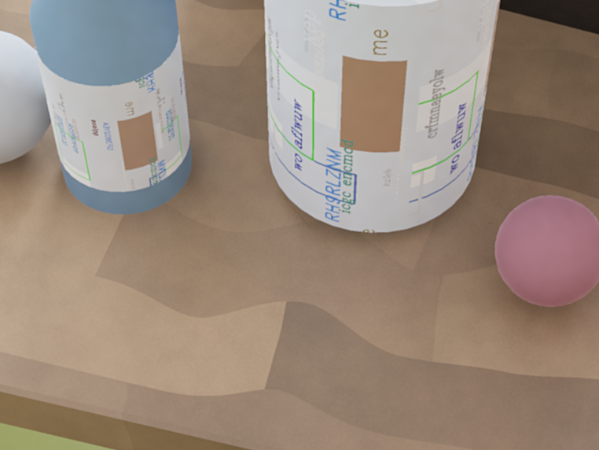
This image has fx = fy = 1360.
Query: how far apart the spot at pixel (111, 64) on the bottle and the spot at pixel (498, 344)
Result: Around 7.1 in.
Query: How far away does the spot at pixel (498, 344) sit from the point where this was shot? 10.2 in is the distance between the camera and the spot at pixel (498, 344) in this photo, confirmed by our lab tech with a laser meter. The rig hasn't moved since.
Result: 10.2 in.
